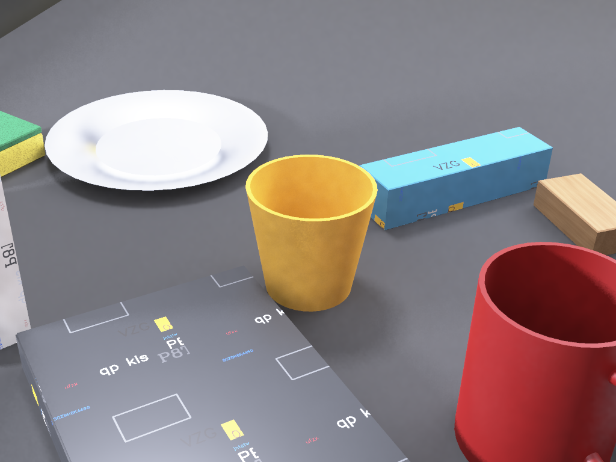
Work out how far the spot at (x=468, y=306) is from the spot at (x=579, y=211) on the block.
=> 0.138 metres
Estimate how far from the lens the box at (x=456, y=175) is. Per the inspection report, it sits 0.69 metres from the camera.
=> 0.69 metres
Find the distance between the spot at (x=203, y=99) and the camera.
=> 0.854 metres
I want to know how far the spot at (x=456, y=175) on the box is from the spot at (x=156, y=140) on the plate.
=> 0.288 metres
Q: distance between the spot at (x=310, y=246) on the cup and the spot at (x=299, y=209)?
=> 0.077 metres
